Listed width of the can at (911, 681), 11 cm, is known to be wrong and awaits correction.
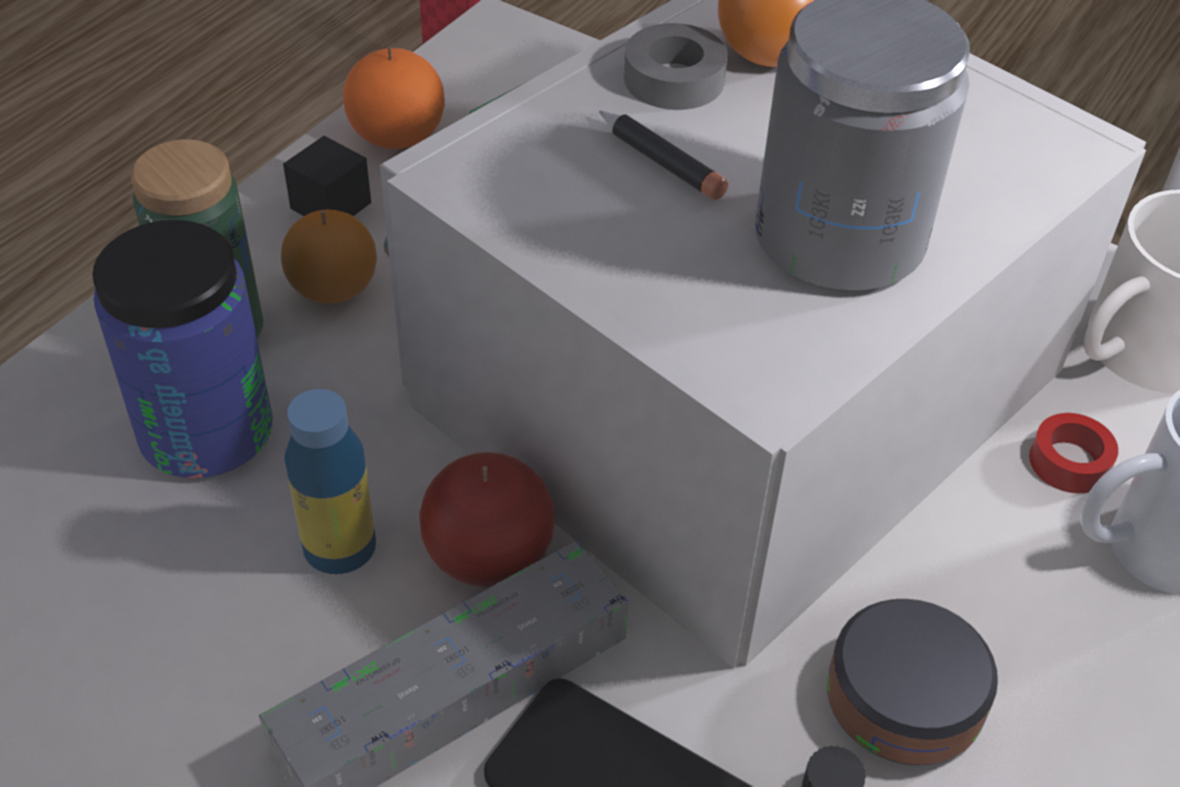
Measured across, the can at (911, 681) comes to 8.3 cm.
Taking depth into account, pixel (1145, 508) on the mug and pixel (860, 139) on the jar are 30 cm apart.
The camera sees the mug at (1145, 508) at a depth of 81.2 cm.
